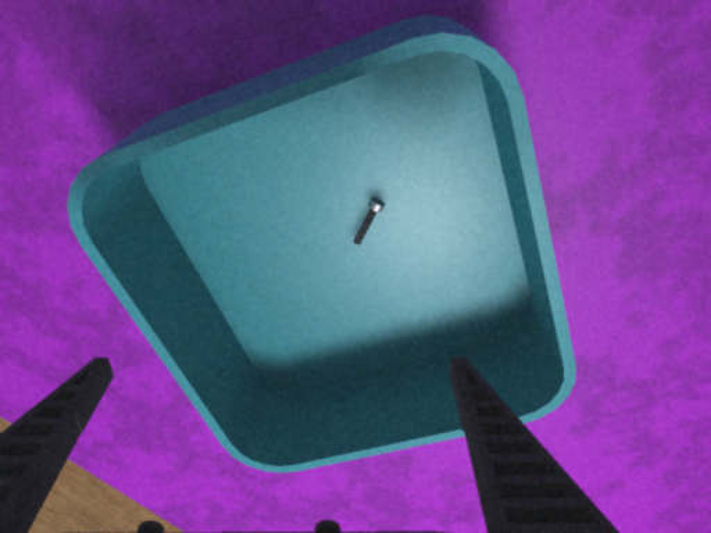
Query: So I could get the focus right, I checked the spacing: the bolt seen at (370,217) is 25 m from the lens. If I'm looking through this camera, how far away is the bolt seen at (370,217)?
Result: I think there's been a mix-up: it looks like 24.9 cm, not 25 m.
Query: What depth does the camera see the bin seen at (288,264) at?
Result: About 27.1 cm.
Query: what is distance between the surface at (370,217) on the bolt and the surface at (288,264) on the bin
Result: It comes to 5.3 cm.
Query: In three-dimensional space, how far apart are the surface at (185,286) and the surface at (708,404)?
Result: Around 31.3 cm.
